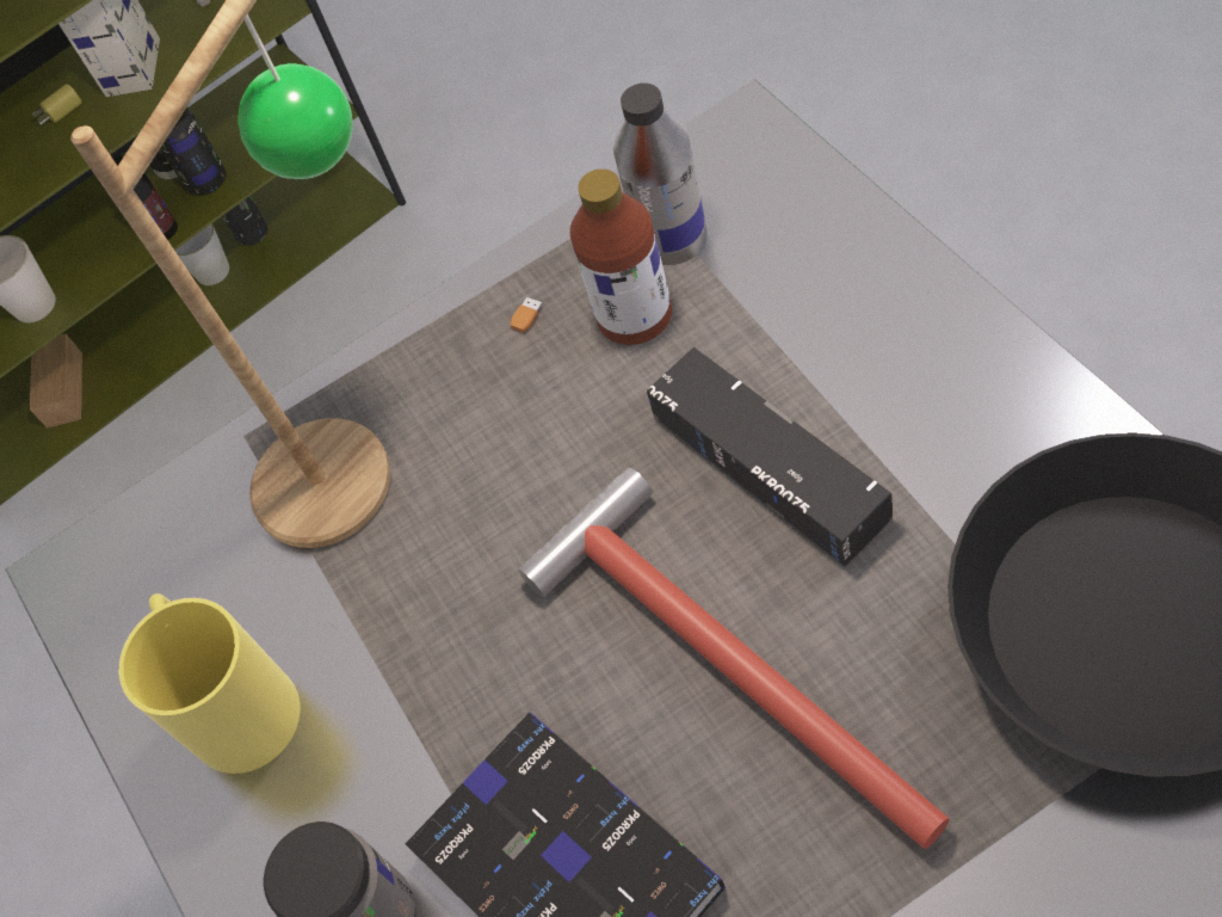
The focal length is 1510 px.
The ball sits 91 cm from the camera.
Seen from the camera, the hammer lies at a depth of 100.8 cm.
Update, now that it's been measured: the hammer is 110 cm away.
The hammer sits 110 cm from the camera.
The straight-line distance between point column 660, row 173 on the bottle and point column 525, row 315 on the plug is 18 cm.
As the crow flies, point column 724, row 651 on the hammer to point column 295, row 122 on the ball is 47.7 cm.
